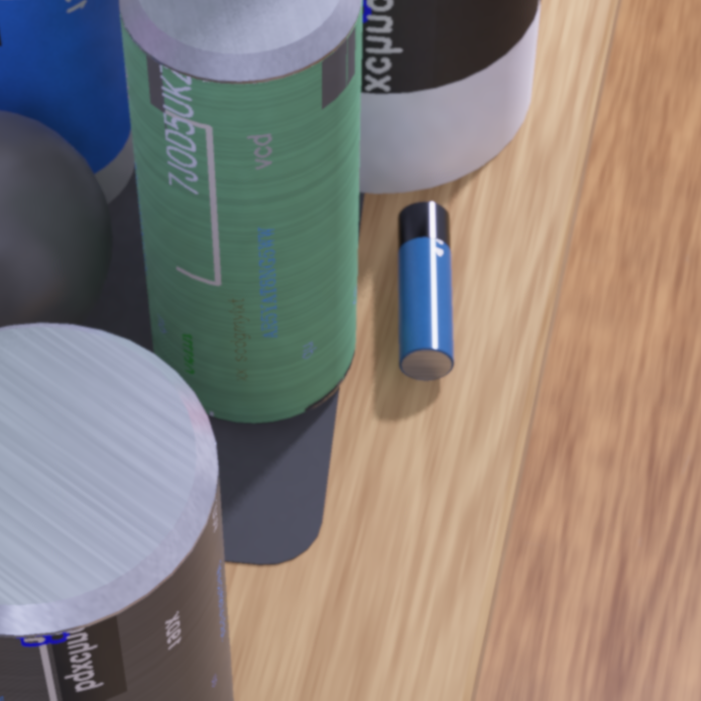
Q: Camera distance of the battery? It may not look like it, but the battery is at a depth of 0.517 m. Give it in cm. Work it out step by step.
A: Depth = 51.7 cm (from the question)
So the depth is 51.7 cm.
